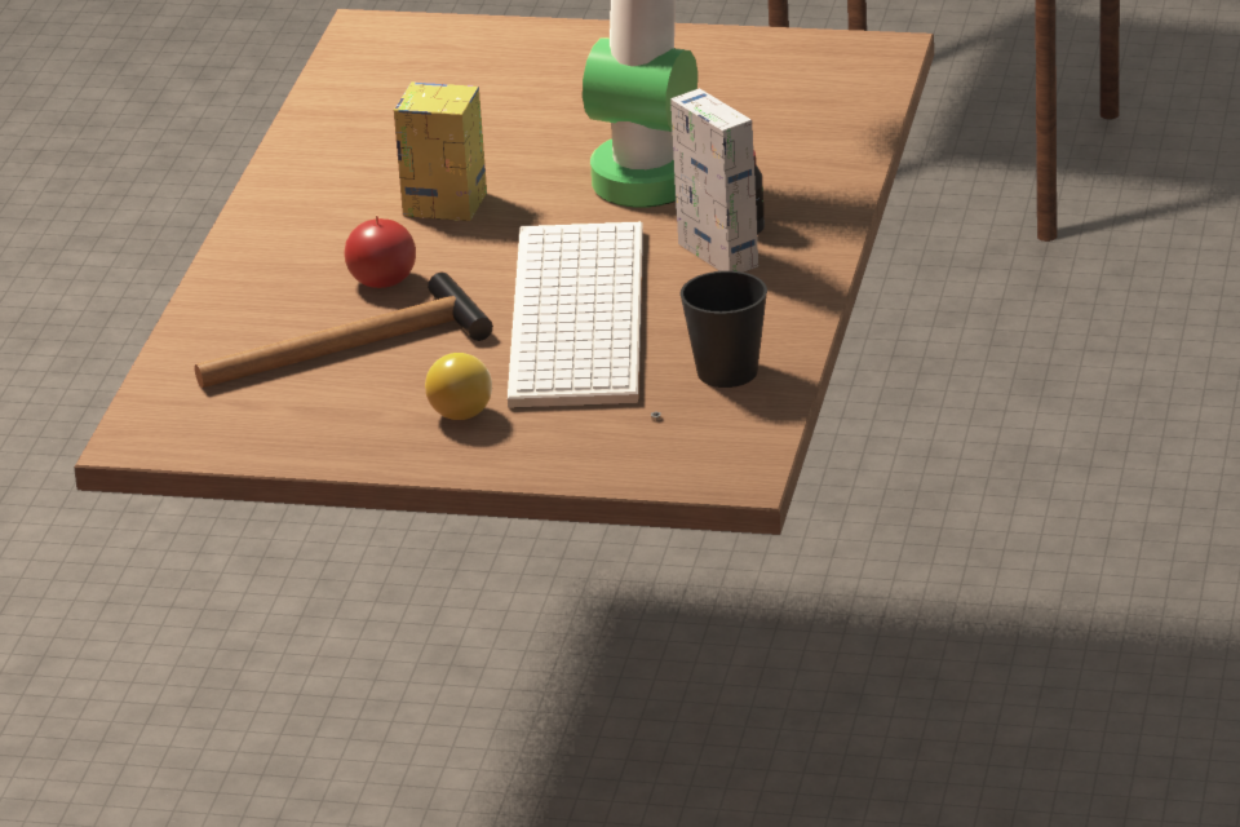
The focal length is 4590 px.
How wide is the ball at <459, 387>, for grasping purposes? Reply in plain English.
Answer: The ball at <459, 387> measures 0.06 m across.
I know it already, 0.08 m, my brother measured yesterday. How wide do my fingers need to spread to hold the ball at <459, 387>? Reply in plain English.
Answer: The width of the ball at <459, 387> is 0.08 m.
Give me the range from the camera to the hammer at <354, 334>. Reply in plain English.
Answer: The hammer at <354, 334> is at a depth of 5.76 m.
